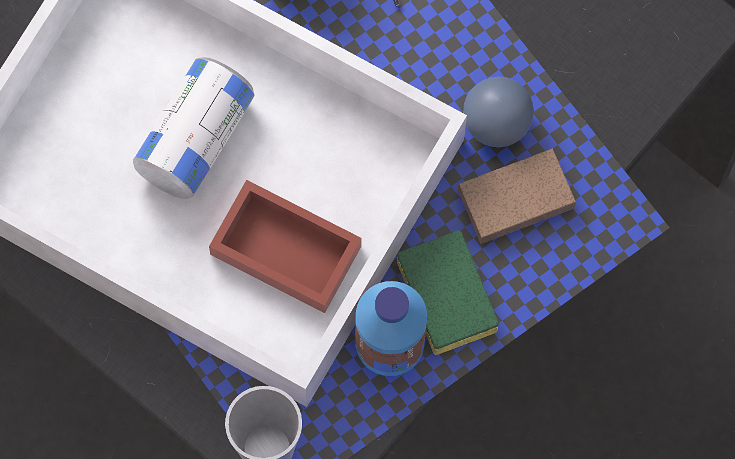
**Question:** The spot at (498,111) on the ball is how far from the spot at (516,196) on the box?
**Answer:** 0.3 feet

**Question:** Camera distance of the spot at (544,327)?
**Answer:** 11.2 feet

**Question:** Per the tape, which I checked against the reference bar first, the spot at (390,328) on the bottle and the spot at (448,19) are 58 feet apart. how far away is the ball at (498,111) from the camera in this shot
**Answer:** 8.8 feet

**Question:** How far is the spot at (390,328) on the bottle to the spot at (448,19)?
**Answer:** About 1.2 feet, going by the photo. Is 58 feet a typo?

